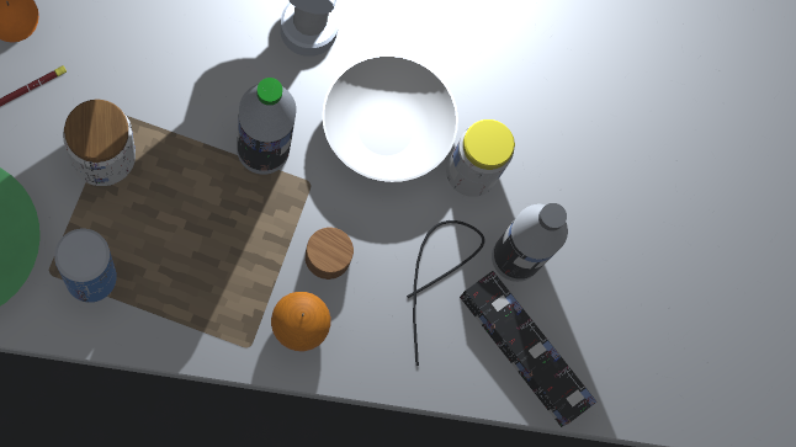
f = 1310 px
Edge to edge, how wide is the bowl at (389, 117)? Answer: About 17 centimeters.
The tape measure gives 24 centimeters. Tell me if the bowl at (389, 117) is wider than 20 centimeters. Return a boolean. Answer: True
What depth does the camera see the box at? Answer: About 222 centimeters.
